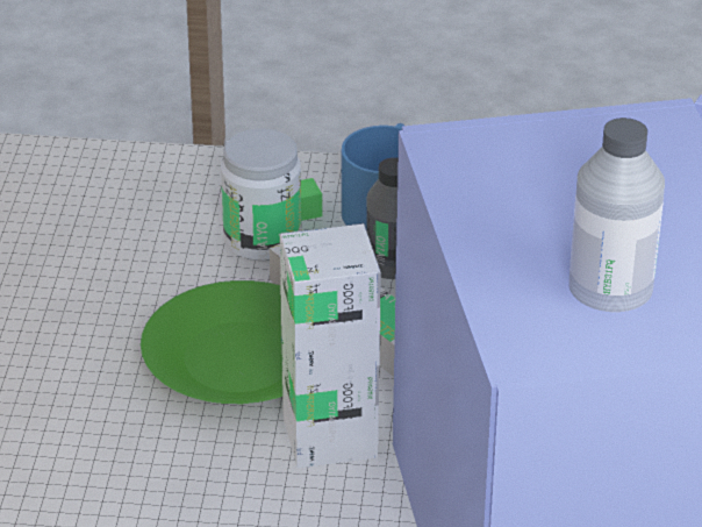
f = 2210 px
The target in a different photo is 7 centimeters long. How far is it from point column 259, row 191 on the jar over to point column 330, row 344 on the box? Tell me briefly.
Straight line: 30 centimeters.
